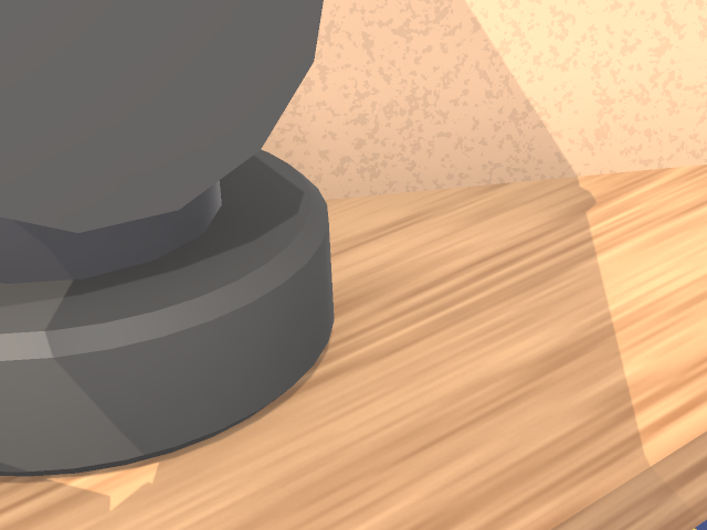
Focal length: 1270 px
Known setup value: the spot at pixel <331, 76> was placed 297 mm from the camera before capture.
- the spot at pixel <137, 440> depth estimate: 208 mm
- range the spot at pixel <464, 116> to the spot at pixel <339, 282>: 61 mm
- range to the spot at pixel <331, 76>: 297 mm
